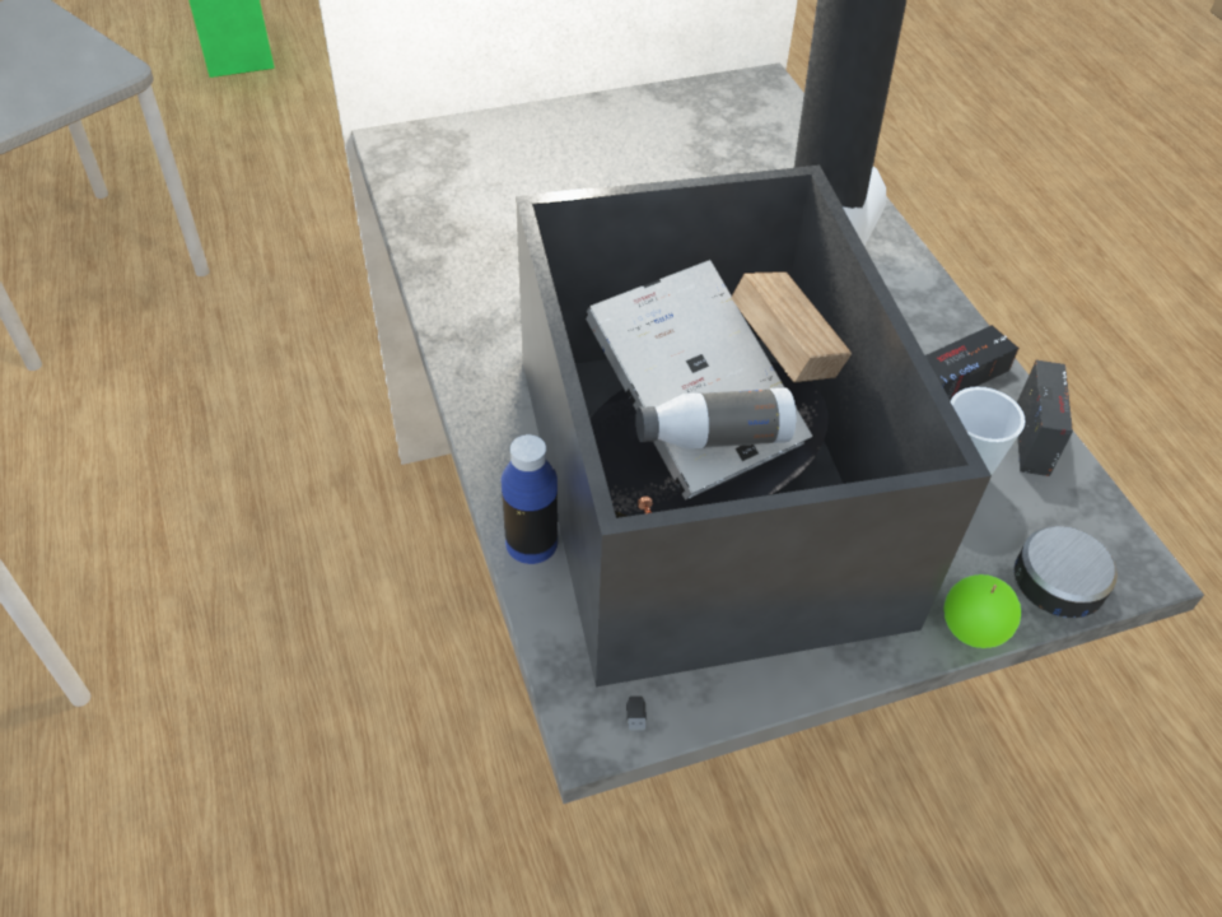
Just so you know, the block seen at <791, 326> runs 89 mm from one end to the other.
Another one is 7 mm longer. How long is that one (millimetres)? 96
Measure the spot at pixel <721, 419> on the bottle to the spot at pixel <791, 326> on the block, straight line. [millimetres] 85
